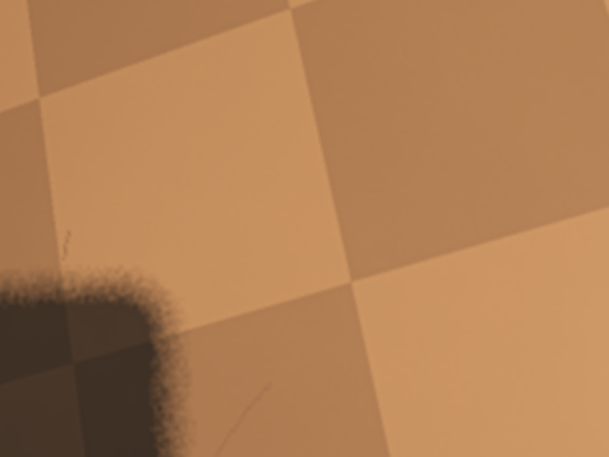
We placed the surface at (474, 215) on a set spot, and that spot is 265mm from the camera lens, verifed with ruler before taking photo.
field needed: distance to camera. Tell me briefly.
That's 265mm.

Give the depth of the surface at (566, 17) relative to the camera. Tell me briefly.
269mm from the camera.

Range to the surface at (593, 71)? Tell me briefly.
It's 264mm away.

